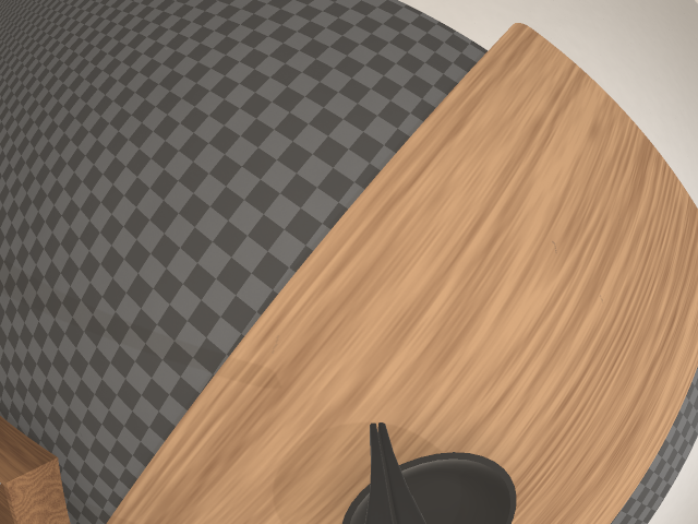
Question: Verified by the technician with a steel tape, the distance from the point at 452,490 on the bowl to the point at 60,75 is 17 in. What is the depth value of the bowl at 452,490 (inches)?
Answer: roughly 6 in

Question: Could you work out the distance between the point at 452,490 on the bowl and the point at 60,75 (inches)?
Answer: 17 in

